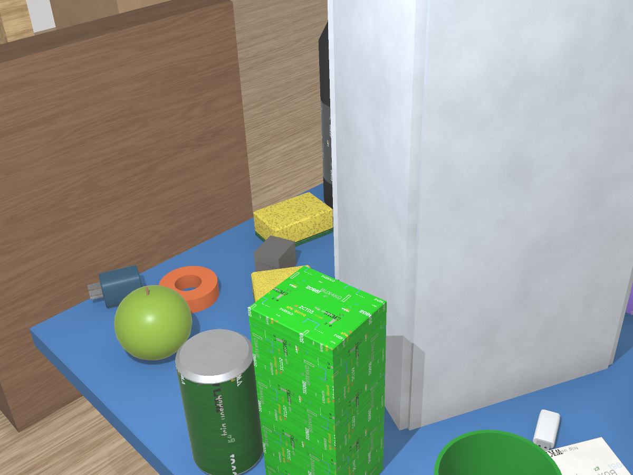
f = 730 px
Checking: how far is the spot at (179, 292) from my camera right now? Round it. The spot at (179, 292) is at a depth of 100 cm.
100 cm.

